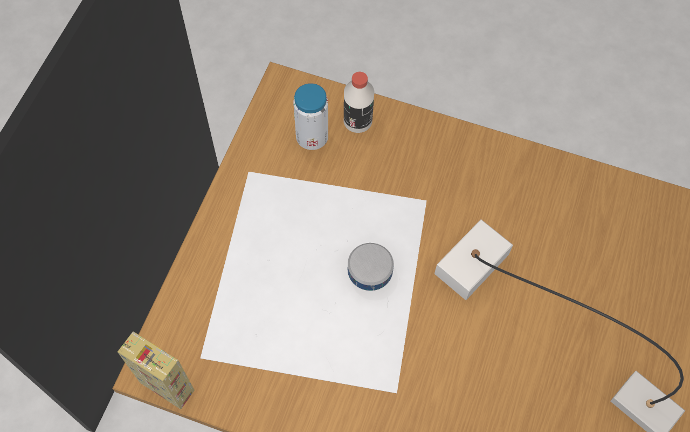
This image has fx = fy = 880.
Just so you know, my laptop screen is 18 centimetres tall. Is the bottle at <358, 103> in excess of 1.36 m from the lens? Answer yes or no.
yes

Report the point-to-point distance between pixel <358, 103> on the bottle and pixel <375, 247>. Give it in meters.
0.28 m

